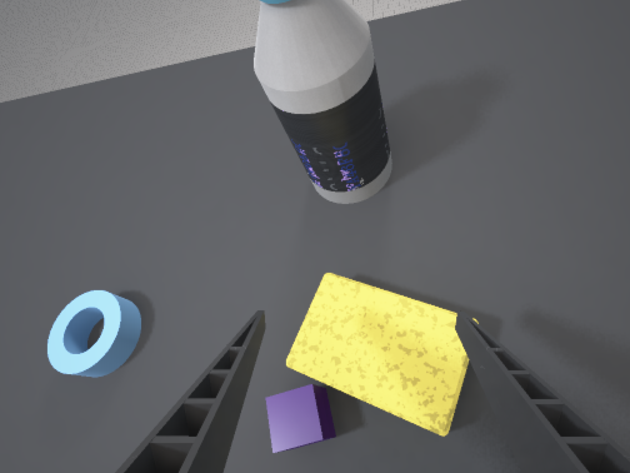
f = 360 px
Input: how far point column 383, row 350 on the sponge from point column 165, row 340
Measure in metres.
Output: 0.155 metres.
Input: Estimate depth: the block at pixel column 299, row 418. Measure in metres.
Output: 0.174 metres.
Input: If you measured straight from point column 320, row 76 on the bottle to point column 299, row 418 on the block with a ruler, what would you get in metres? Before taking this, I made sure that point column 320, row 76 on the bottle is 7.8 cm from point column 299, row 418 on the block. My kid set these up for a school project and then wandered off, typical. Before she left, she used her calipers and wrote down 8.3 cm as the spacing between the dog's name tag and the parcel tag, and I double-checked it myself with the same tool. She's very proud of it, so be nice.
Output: 0.078 metres.
